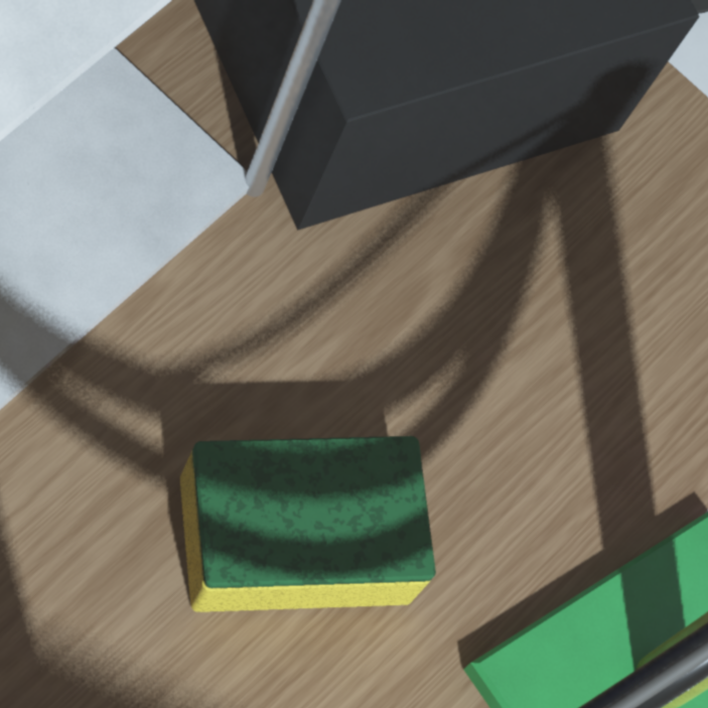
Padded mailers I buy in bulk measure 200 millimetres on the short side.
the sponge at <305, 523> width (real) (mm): 66
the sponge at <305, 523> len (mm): 93
